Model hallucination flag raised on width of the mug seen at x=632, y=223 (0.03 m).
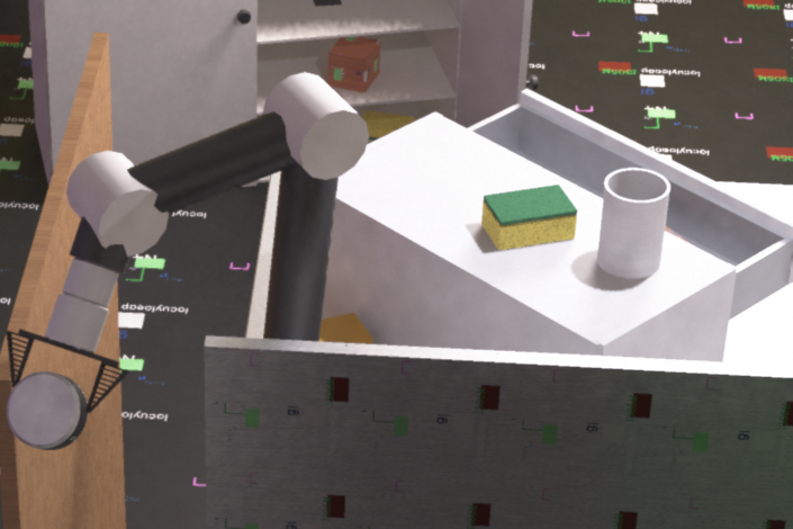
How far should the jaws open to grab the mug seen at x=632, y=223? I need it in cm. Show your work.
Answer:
Depth ≈ 285.4 cm
Edge pixels: (601, 219), (663, 227)
Span in pixels = √((663 - 601)² + (227 - 219)²) = 63 px
Focal length ≈ 2480 px
Physical span = depth · span in pixels / focal length = 285.4 · 63 / 2480 = 7.3 cm
